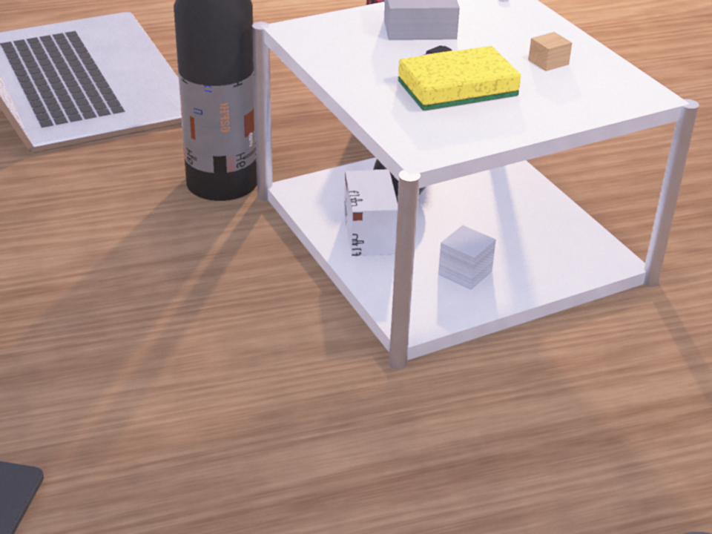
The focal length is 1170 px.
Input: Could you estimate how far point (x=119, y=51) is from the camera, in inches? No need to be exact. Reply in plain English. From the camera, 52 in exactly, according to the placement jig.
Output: The camera is 52 in from point (x=119, y=51).
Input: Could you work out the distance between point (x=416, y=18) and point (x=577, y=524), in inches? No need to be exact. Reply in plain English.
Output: I get 17 in.
